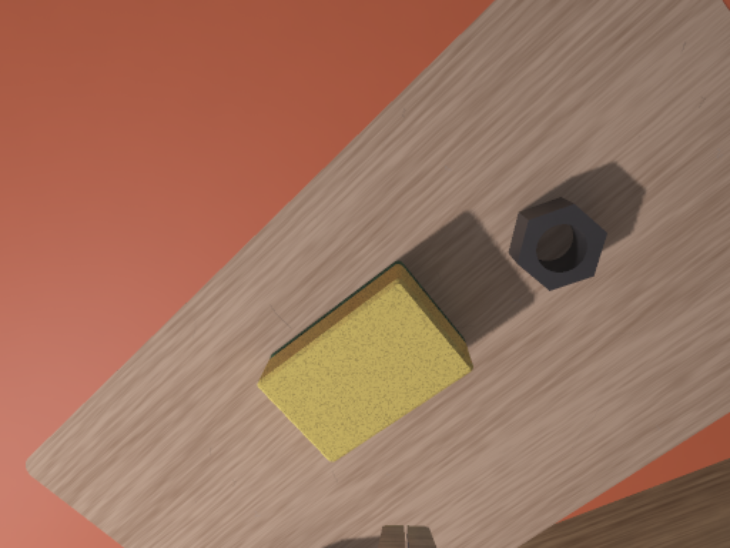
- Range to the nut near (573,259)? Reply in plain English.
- That's 257 millimetres.
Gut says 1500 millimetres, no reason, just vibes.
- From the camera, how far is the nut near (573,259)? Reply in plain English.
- 257 millimetres.
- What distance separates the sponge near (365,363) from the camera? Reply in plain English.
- It's roughly 256 millimetres from the lens.
